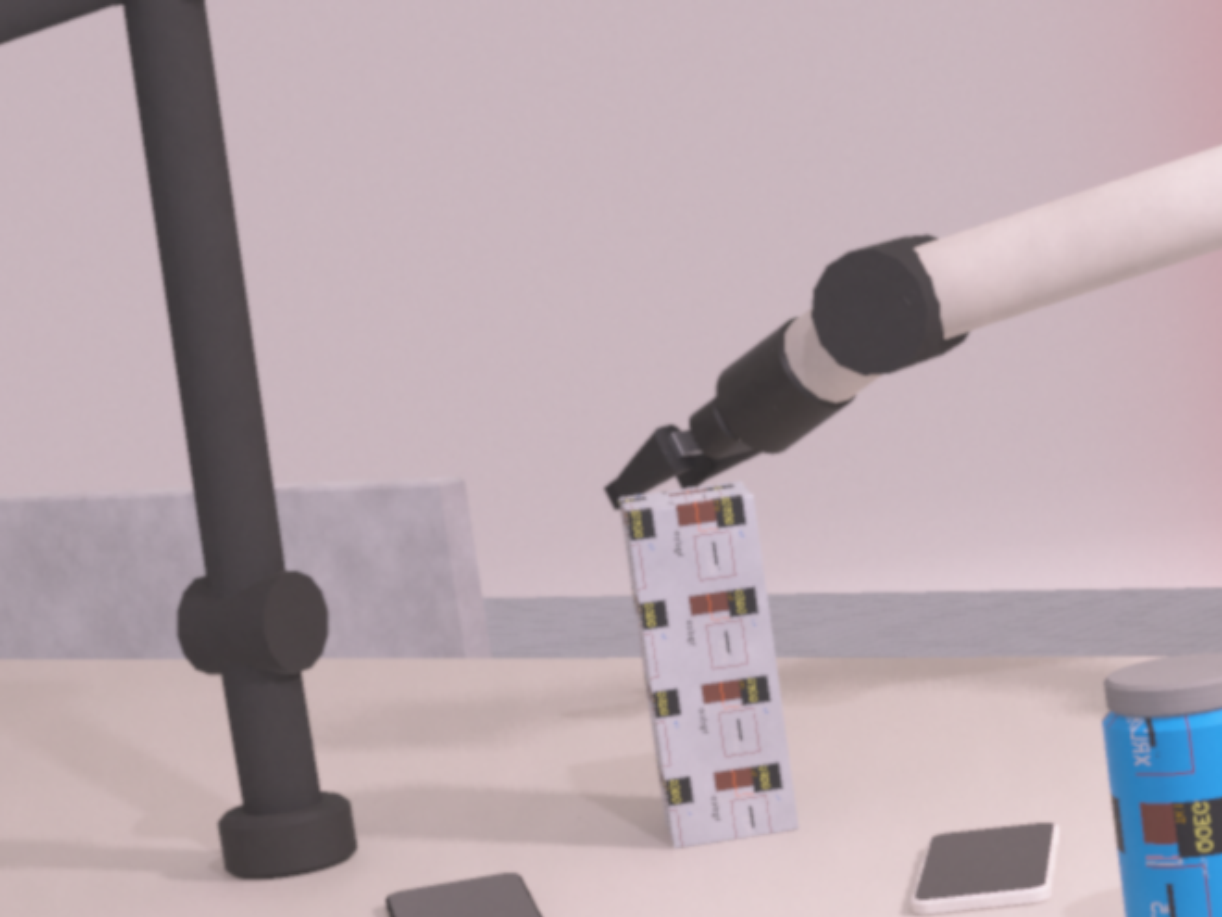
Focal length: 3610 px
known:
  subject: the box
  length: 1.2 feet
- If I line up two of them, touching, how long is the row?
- That would be 2.4 feet.
